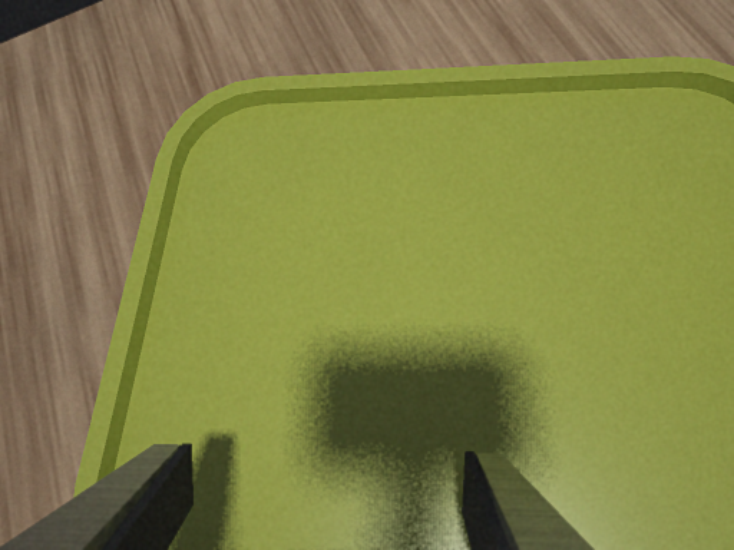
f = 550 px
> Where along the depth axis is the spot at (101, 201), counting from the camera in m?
0.205
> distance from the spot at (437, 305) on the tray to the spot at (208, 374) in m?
0.074
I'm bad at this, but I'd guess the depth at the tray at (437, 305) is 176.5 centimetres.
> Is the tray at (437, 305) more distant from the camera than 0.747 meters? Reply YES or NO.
NO.
